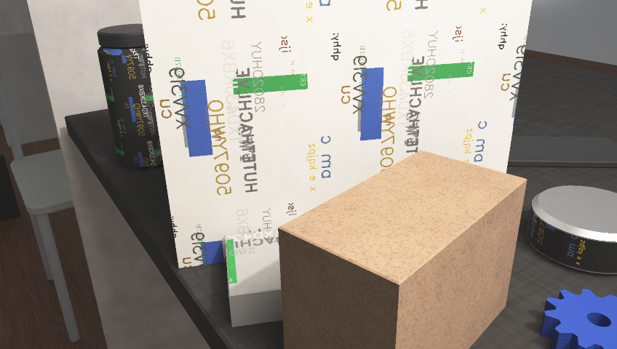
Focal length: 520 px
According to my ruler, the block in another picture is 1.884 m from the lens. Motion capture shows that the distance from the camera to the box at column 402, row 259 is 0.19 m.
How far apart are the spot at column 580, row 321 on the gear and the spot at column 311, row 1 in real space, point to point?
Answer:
It comes to 0.209 m.
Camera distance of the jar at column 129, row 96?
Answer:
Depth: 0.43 m.
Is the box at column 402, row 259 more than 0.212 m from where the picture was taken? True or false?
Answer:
false
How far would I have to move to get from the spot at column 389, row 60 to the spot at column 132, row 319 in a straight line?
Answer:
0.651 m
